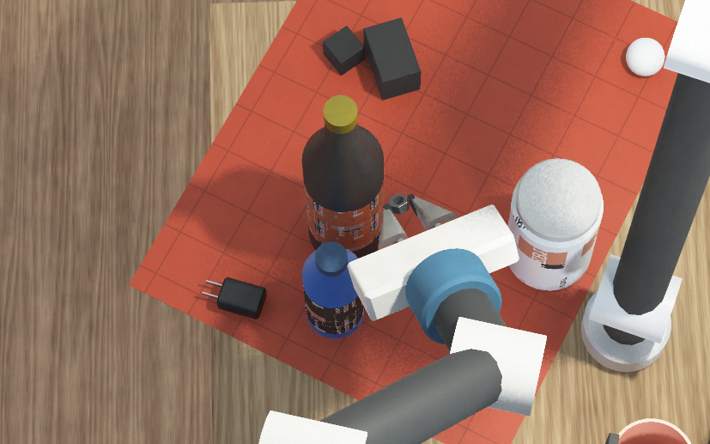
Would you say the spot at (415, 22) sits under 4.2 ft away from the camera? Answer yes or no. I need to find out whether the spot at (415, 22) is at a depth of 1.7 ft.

No.

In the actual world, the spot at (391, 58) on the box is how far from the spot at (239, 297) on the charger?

Approximately 1 ft.

